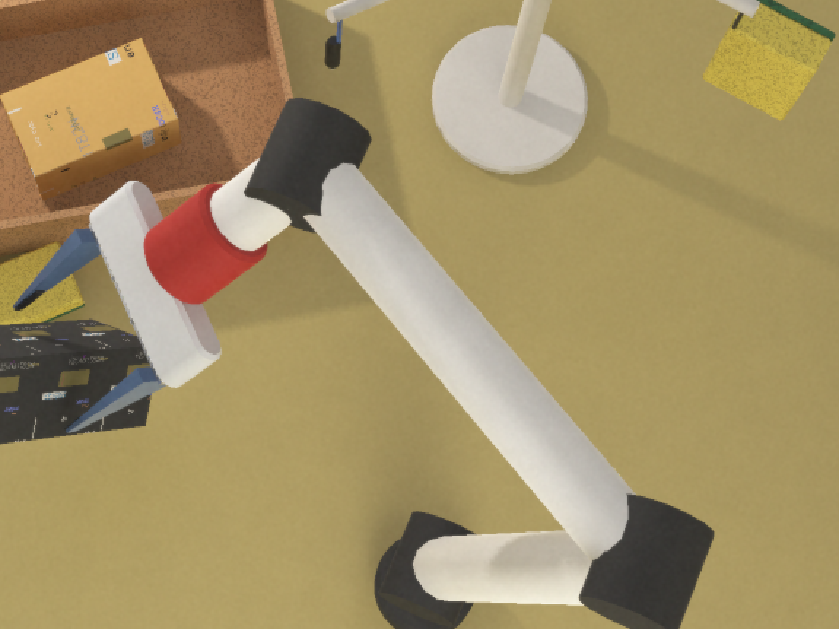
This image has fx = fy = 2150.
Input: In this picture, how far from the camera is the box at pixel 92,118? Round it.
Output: Around 6 ft.
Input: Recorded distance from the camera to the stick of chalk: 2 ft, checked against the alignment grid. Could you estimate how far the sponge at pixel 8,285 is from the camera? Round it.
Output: Around 6 ft.
